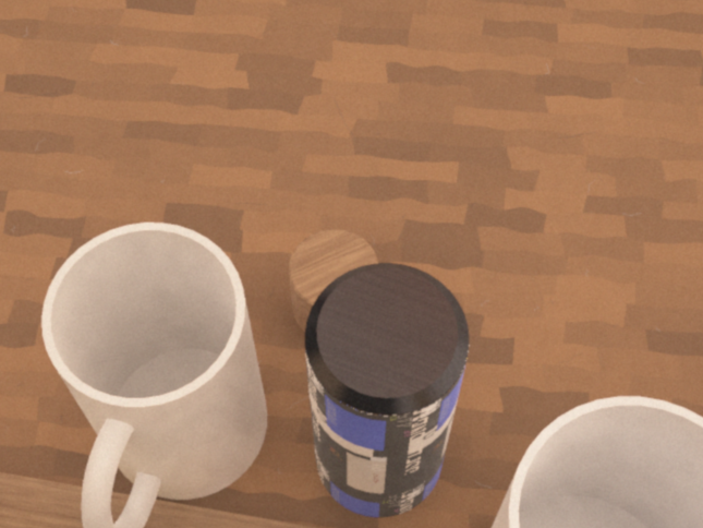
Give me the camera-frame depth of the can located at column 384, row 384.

About 354 mm from the camera.

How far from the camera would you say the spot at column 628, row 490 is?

Looks like 445 mm.

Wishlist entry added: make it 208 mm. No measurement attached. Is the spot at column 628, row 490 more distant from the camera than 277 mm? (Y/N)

Y.

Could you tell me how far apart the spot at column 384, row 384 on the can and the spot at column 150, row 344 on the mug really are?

Just about 163 mm.

